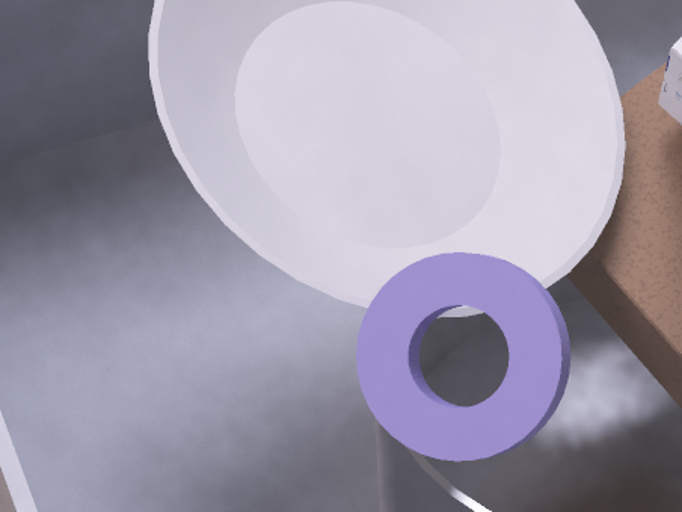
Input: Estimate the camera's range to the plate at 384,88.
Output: 4.6 feet
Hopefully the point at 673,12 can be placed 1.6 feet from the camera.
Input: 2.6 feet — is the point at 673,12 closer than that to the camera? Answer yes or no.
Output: No
